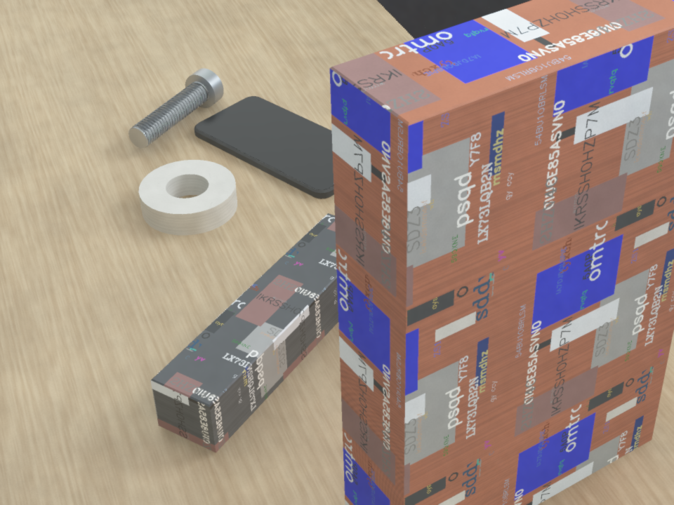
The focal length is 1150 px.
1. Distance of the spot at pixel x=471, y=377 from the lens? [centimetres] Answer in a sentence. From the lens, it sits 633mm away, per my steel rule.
No need to estimate: it's 63.3 centimeters.
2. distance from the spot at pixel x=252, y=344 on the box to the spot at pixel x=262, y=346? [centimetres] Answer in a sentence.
I get 0.8 centimeters.
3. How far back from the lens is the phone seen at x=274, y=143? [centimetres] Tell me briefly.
Depth: 109.3 centimeters.
